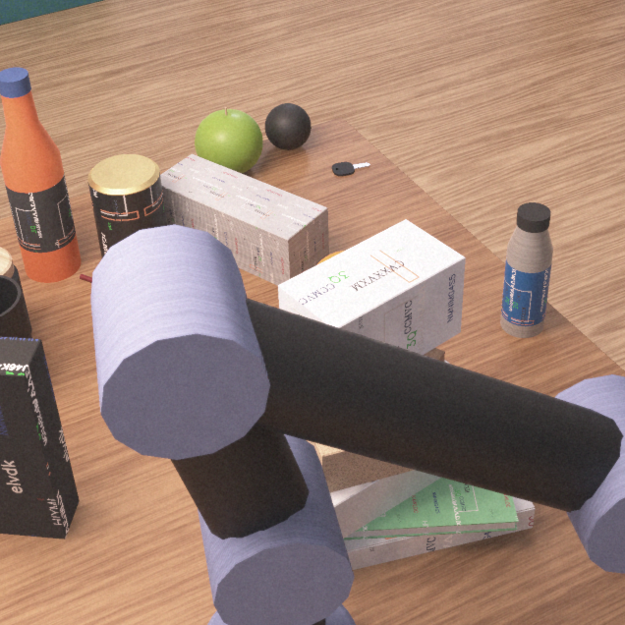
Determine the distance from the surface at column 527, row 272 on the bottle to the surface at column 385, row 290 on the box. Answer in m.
0.292 m
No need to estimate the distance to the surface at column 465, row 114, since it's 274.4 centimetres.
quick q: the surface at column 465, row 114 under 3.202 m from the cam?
yes
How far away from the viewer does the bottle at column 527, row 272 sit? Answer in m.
The depth is 1.039 m.
